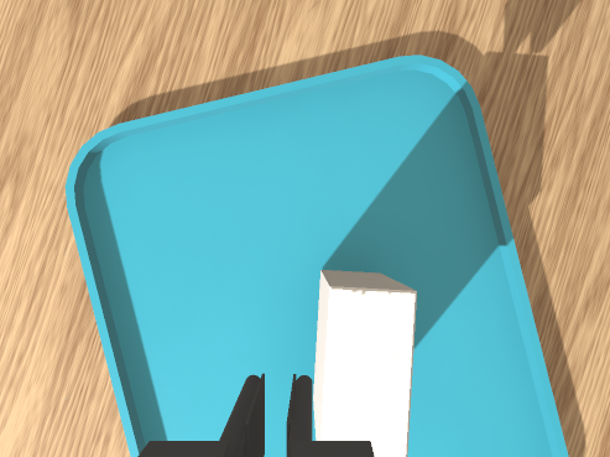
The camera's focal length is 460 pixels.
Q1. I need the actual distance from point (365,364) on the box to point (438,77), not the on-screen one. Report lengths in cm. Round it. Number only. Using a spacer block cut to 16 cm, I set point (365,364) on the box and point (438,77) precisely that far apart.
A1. 16

